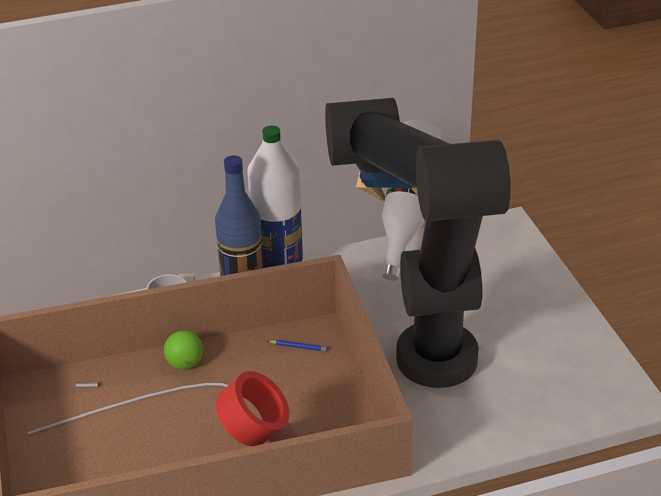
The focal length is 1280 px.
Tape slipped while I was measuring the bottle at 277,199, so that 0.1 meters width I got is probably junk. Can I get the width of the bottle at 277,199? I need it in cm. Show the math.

Depth ≈ 217.5 cm
Endpoints: (250, 198), (300, 194)
Span in pixels = √((300 − 250)² + (198 − 194)²) = 50 px
Real span = depth × span in pixels / focal length = 217.5 × 50 / 1280 = 8.5 cm
